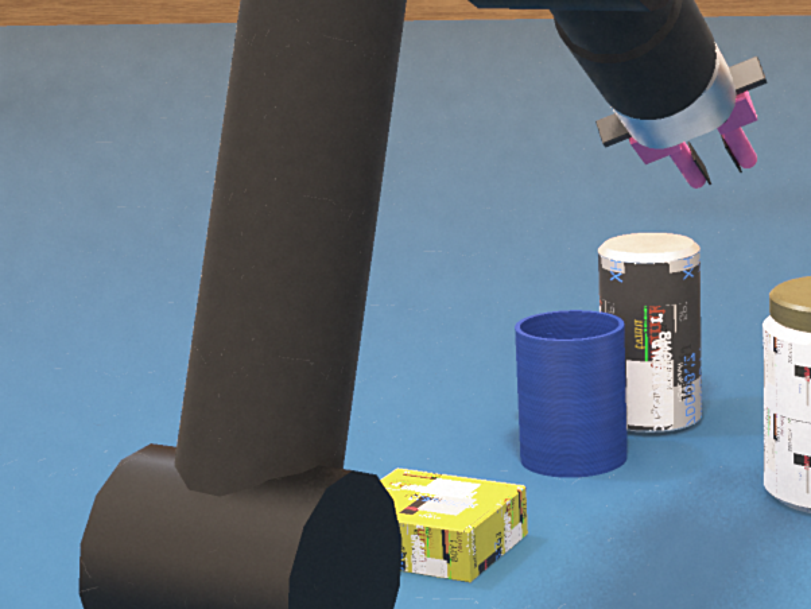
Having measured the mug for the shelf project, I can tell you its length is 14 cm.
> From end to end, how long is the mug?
14 cm
